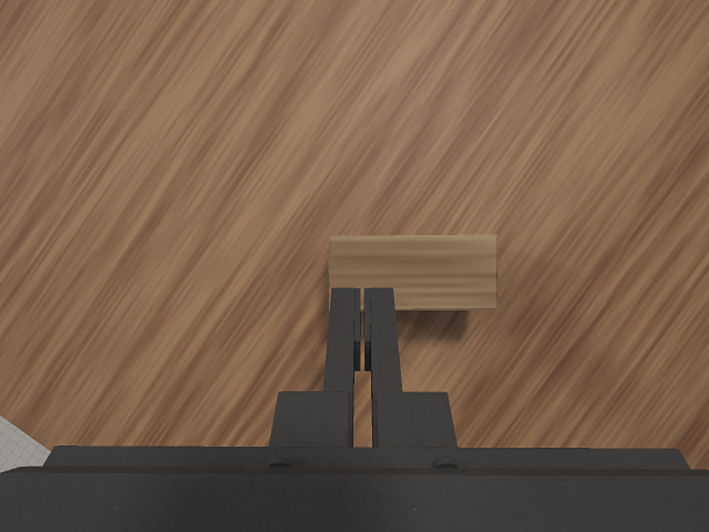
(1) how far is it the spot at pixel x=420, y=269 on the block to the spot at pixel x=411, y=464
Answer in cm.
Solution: 10.4
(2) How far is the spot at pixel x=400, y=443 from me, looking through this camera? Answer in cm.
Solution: 10.3
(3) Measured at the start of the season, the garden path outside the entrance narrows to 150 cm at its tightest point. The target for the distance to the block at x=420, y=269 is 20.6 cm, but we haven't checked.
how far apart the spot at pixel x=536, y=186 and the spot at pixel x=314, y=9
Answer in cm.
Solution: 14.5
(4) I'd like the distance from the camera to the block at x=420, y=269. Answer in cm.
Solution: 19
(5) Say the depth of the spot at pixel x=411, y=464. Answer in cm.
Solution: 9.5
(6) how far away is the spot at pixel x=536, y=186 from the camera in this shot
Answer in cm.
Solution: 23.3
